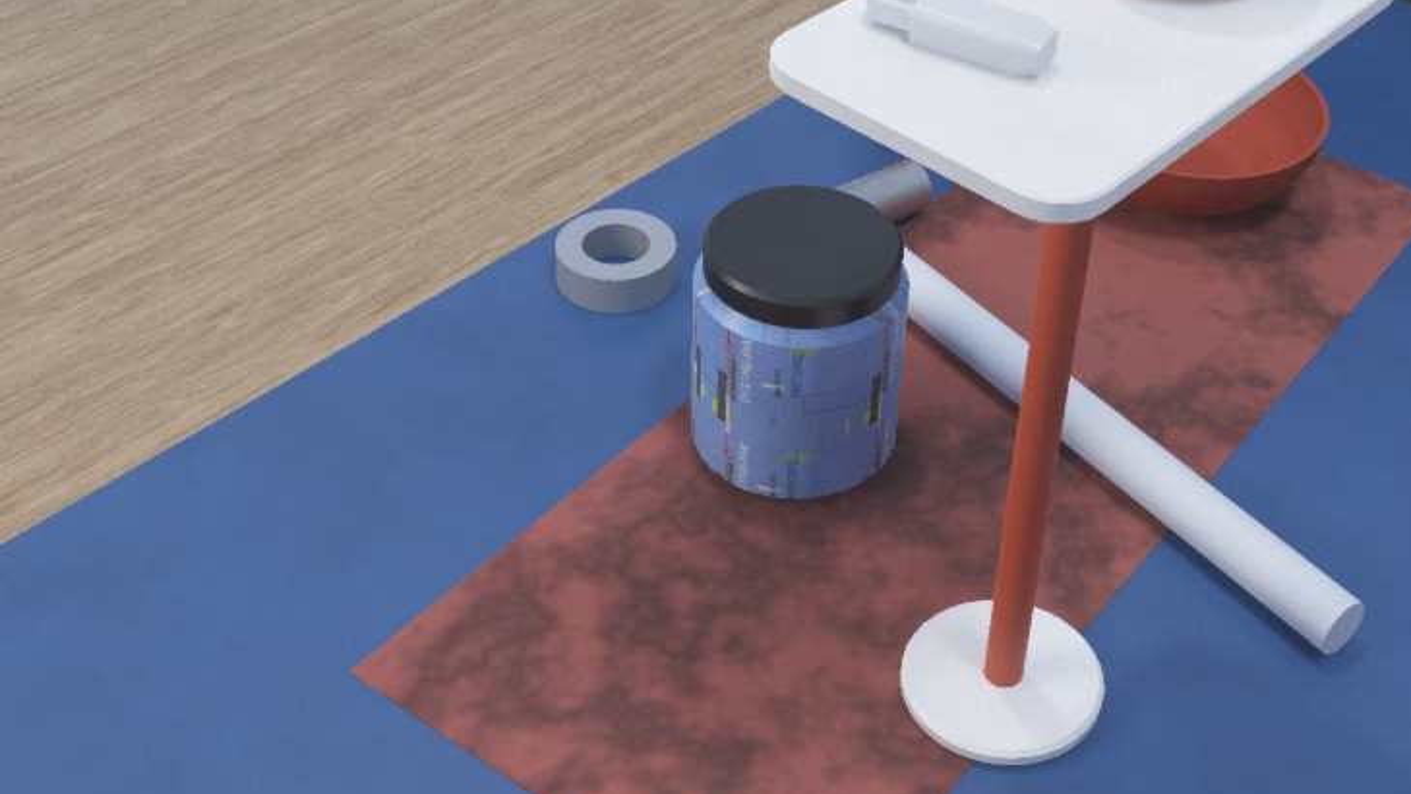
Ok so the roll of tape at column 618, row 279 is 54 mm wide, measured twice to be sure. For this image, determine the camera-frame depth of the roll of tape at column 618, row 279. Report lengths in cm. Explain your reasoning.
Physical size = 5.4 cm (given)
Edges: (556, 261), (674, 261)
Apparent size = 674 - 556 = 118 px
Focal length ≈ 1970 px
Depth = focal length · physical size / apparent size = 1970 · 5.4 / 118 = 90.2 cm
